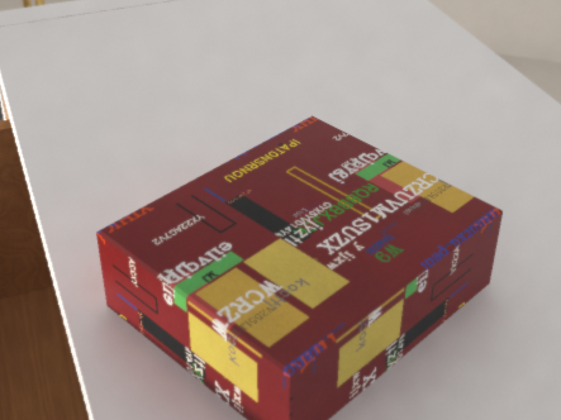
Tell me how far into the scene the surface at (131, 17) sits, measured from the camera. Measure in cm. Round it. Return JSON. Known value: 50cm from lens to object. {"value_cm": 50}
